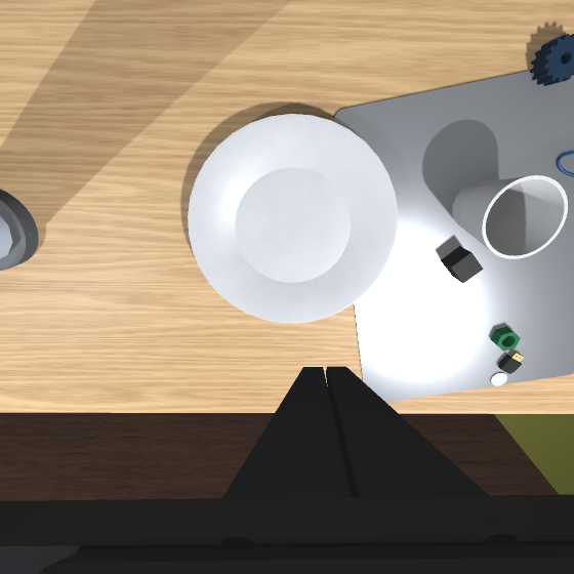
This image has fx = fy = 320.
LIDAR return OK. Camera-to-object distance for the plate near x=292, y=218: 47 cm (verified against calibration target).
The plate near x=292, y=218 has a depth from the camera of 47 cm.
